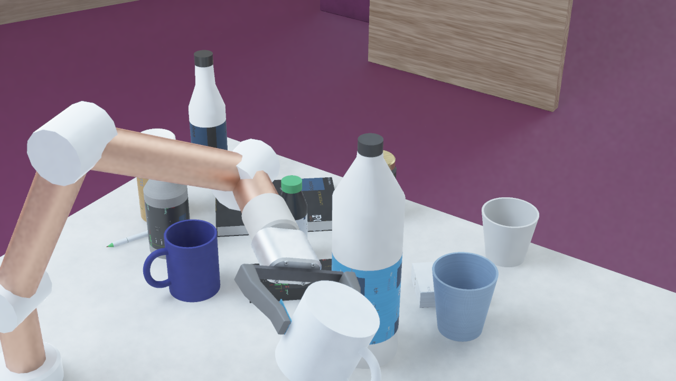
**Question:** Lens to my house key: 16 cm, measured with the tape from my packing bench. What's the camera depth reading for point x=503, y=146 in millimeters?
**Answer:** Roughly 3080 millimeters.

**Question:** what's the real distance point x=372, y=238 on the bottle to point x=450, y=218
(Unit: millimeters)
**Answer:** Roughly 436 millimeters.

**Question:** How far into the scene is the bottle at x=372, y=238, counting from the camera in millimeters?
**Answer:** Roughly 1142 millimeters.

